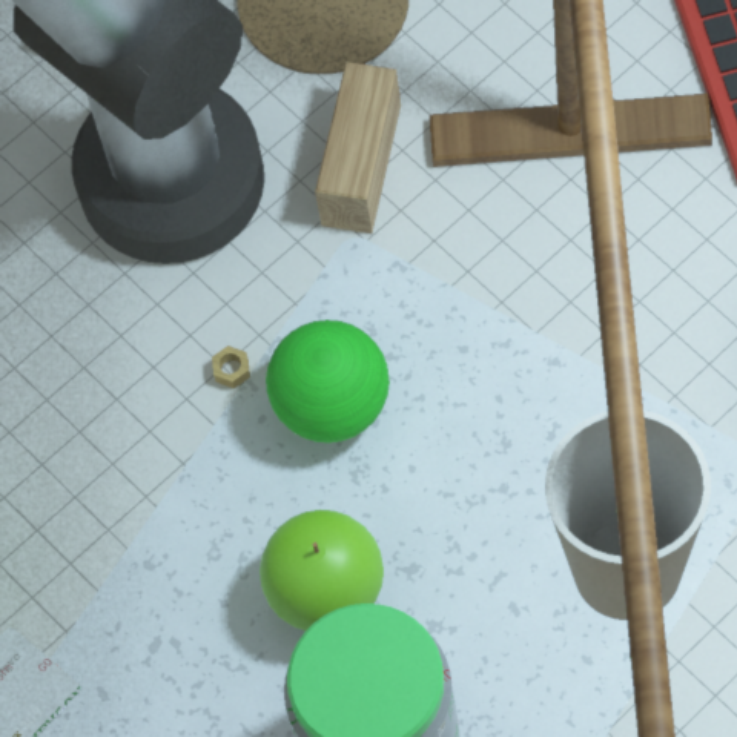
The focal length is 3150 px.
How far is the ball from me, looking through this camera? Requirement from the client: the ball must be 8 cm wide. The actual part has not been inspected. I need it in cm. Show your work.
Physical size ≈ 6.6 cm
Opposite edges: (266, 380), (389, 380)
Size in the image = 389 - 266 = 123 px
Distance = focal length · physical size / size in the image = 3150 · 6.6 / 123 = 169.0 cm
